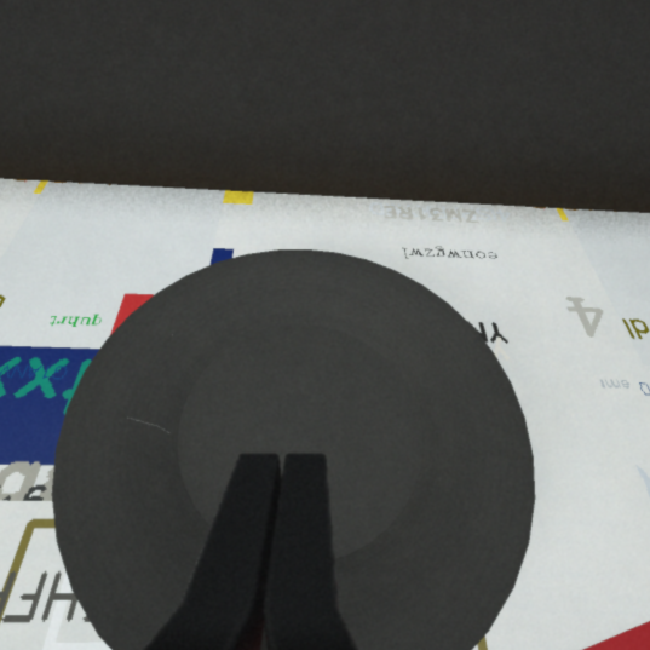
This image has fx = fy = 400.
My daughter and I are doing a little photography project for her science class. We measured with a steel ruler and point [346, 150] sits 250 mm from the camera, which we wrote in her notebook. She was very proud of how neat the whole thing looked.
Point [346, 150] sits 250 mm from the camera.
